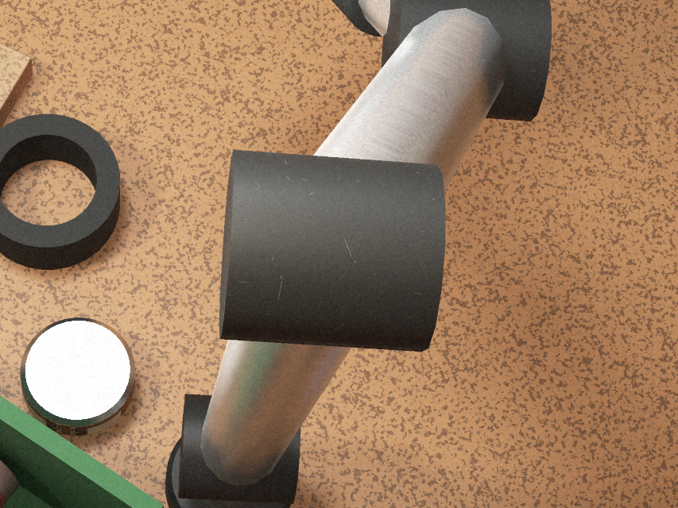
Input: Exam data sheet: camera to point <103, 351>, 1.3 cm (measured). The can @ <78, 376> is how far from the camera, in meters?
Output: 1.3 m
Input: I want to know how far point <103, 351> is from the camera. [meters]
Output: That 1.3 cm doesn't fit this picture. I'd estimate 1.3 m.
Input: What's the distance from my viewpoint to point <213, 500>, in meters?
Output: 1.3 m
